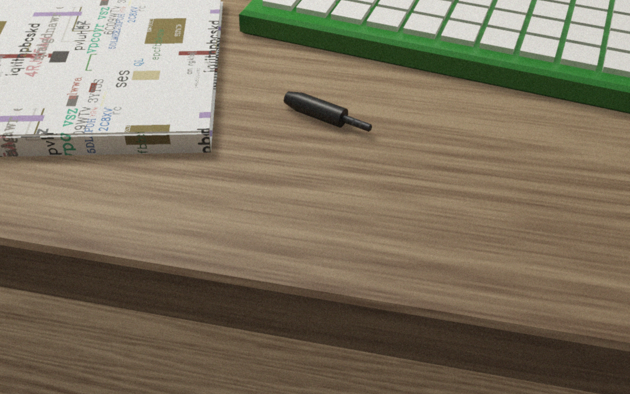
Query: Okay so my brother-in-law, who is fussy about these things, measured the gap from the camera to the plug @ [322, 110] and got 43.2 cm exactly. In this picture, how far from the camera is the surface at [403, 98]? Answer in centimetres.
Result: 45.9 cm.
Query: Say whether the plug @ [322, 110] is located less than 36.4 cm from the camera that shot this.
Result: no
